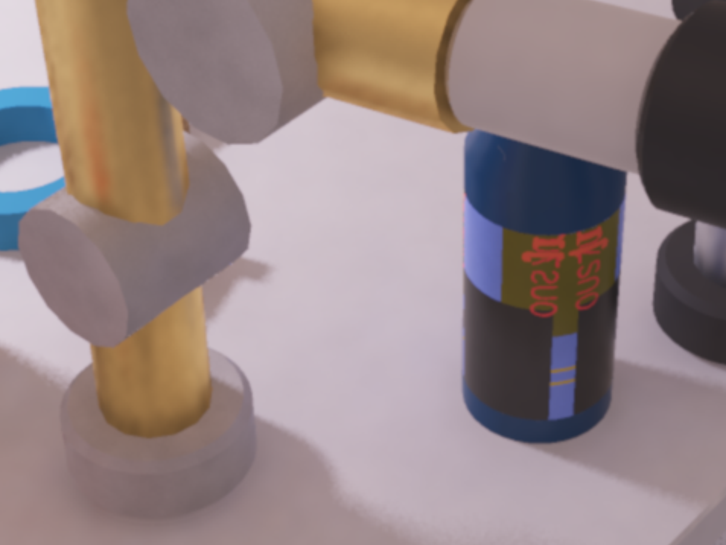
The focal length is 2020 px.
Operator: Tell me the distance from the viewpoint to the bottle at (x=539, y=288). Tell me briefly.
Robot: Its depth is about 85.7 cm.
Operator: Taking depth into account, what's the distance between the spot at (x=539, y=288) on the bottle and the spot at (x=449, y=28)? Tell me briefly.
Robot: Around 30 cm.
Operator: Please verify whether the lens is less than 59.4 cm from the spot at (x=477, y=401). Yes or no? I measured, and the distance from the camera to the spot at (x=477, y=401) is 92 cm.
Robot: No
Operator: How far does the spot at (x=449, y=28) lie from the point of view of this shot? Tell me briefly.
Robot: It's 57.1 cm away.
